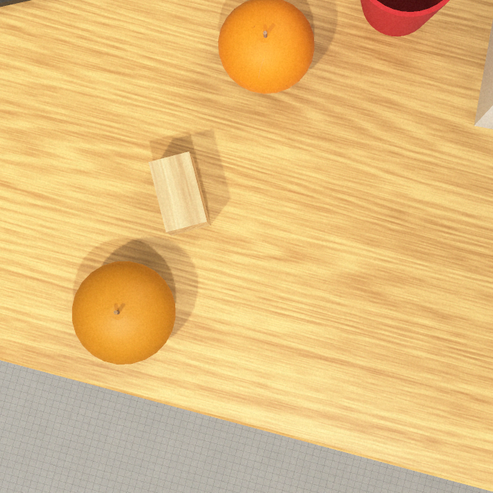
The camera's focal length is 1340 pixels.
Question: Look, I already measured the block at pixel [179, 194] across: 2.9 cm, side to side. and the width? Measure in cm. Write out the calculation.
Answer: True span = 2.9 cm, as given
So the width is 2.9 cm.
